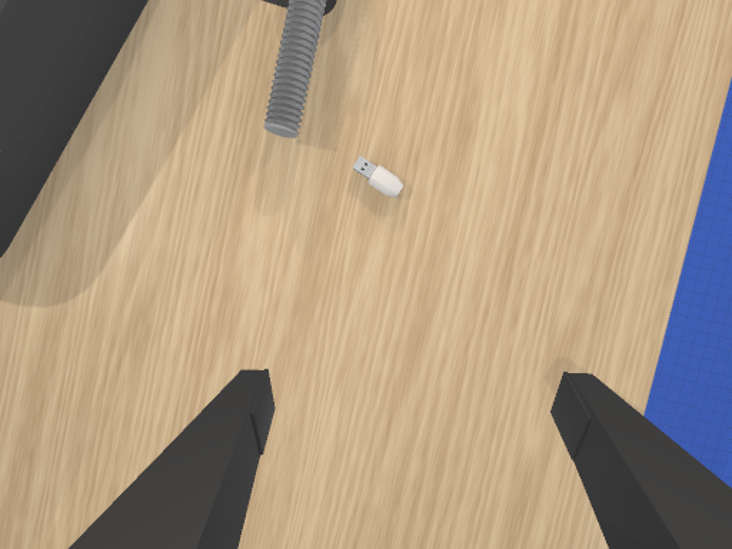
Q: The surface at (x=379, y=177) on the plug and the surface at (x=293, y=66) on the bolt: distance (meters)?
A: 0.074 m
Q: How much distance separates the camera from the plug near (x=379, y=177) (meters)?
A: 0.238 m
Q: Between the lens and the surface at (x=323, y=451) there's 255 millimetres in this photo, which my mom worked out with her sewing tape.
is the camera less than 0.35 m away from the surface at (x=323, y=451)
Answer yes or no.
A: Yes
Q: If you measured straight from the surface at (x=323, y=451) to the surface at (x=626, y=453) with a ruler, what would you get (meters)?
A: 0.206 m
